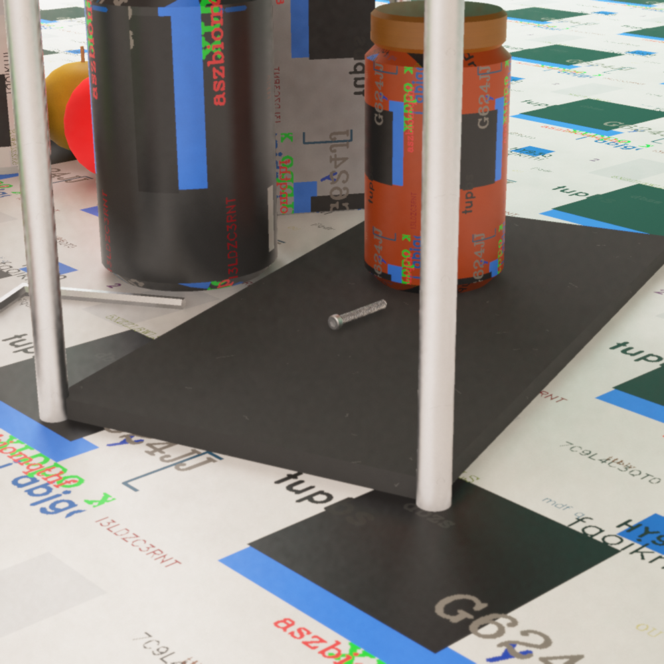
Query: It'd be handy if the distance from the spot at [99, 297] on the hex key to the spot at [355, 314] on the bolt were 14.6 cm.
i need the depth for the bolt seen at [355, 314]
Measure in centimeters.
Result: 58.7
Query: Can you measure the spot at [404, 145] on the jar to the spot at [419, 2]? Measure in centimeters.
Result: 7.2
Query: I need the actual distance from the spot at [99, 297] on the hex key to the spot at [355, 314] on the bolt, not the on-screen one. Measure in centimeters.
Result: 12.6
